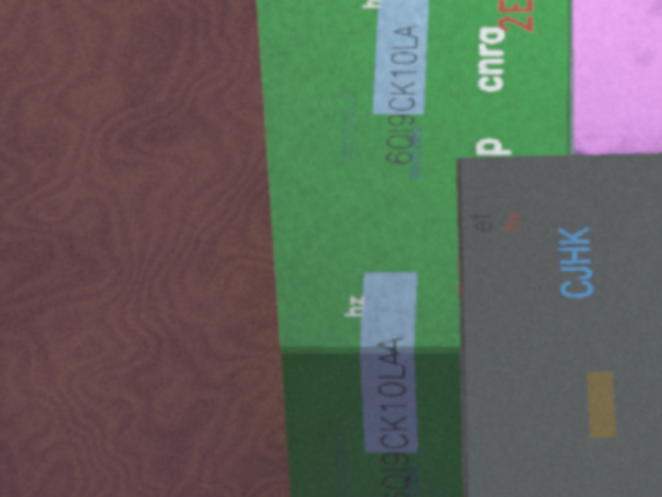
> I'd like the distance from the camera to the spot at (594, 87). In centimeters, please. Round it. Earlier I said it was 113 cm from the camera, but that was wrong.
98 cm
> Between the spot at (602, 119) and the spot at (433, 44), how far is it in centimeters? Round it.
13 cm
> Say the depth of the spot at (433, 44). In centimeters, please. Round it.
85 cm
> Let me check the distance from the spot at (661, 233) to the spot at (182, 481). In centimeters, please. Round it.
9 cm
